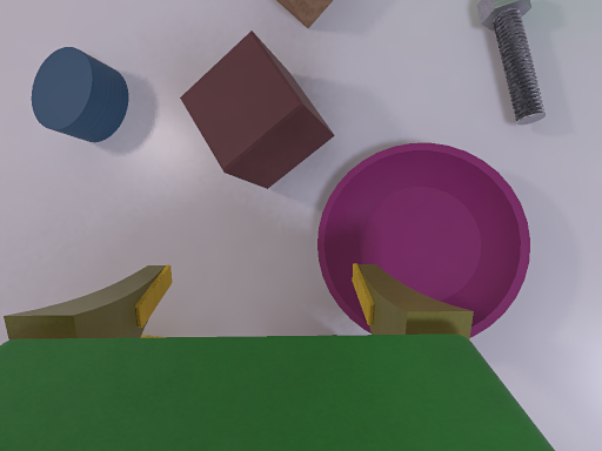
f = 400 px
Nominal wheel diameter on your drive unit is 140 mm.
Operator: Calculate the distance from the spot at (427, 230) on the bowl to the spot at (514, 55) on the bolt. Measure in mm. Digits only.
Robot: 73
